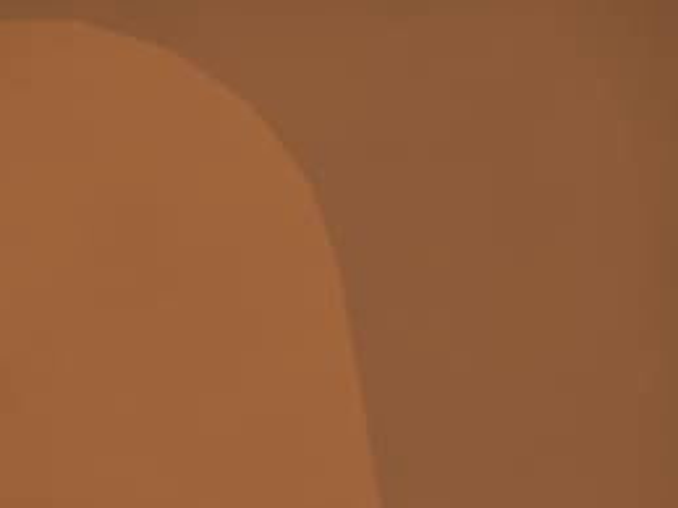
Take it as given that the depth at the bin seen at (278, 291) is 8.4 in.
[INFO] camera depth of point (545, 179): 8.2 in
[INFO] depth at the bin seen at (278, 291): 8.4 in
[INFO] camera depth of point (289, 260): 8.3 in
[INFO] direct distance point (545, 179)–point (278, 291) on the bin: 2.3 in
